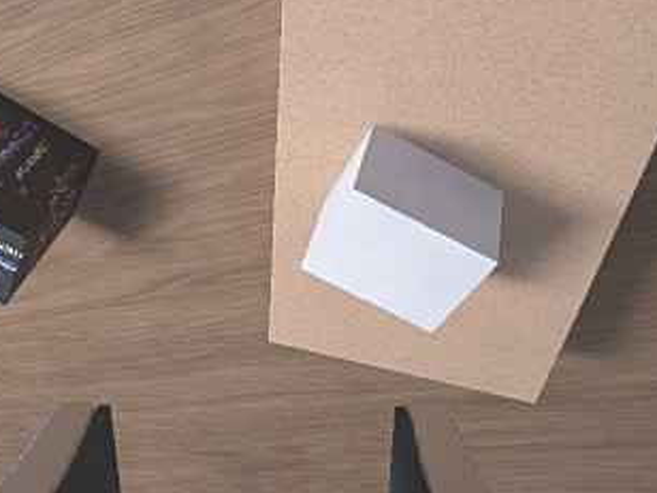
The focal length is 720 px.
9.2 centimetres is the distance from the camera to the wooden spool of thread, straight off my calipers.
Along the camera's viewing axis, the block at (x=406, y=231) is 27.4 centimetres out.
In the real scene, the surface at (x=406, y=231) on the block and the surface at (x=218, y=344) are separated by 27.2 centimetres, point to point.
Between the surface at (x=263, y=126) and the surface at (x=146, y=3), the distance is 8.4 centimetres.
